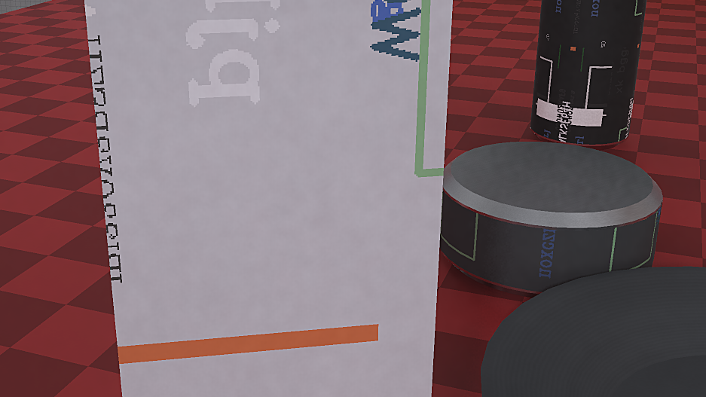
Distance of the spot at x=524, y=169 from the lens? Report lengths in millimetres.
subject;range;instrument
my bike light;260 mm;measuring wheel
Approx. 357 mm.

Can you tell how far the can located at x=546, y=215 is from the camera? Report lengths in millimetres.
Approx. 319 mm.

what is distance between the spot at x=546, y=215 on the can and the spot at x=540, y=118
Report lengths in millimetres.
Approx. 180 mm.

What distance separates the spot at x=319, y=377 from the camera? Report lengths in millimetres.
Approx. 171 mm.

